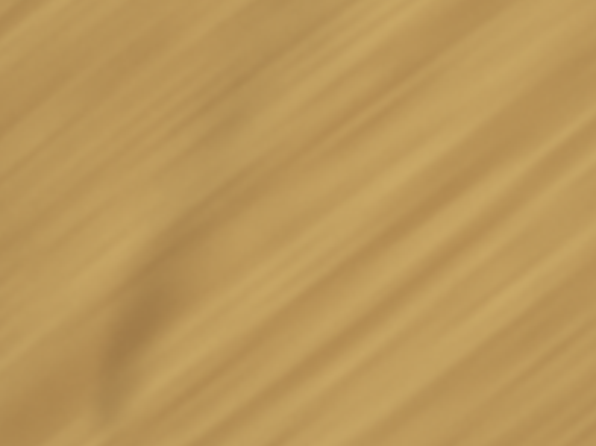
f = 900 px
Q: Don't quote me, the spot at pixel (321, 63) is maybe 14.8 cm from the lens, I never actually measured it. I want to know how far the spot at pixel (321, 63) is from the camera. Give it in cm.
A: about 11.5 cm
